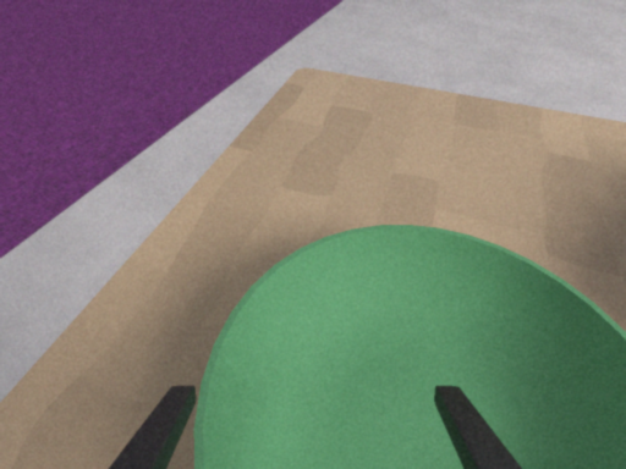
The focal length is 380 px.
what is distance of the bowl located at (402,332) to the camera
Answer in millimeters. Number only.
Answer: 198
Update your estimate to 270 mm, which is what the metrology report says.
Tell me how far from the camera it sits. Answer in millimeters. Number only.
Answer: 270
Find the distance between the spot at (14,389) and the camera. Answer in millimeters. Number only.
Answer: 242
